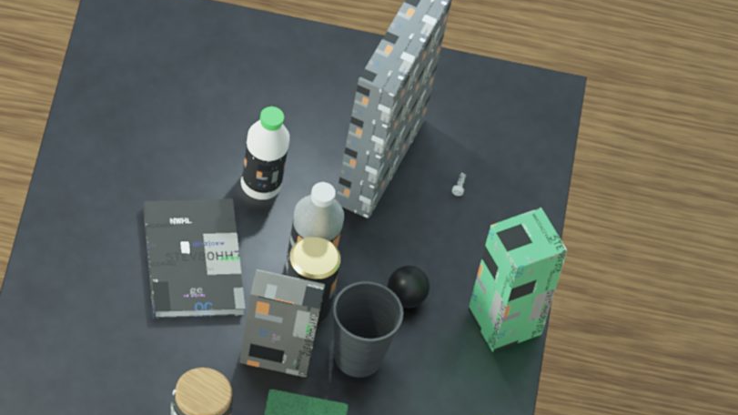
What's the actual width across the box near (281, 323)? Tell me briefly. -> Edge to edge, the box near (281, 323) spans 0.09 meters.
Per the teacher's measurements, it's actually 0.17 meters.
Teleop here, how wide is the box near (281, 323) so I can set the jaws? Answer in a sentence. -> The span of the box near (281, 323) from edge to edge is 0.17 meters.
